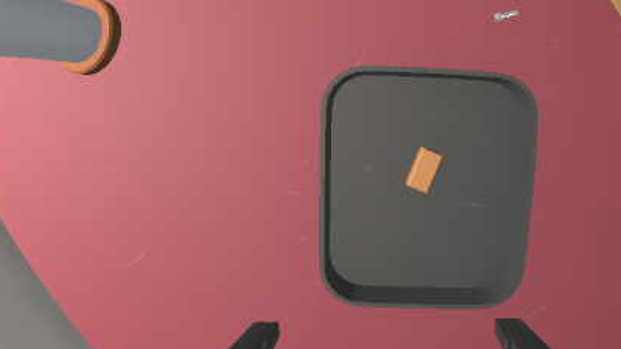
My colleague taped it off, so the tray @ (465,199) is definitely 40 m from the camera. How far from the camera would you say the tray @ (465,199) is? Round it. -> About 40 centimeters, going by the photo. Is 40 m a typo?
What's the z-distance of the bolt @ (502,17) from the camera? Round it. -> roughly 37 centimeters
